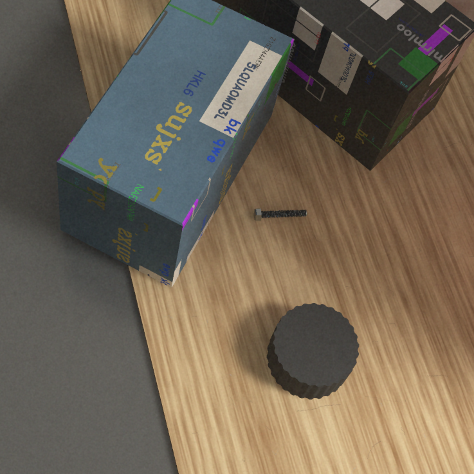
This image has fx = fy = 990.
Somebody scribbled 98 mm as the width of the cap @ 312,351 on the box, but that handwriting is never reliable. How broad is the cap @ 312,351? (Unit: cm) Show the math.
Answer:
Distance from the camera ≈ 46.4 cm
Edges: (275, 328), (349, 374)
Span in pixels = √((349 - 275)² + (374 - 328)²) = 87 px
Real span = distance from the camera · span in pixels / focal length = 46.4 · 87 / 990 = 4.1 cm
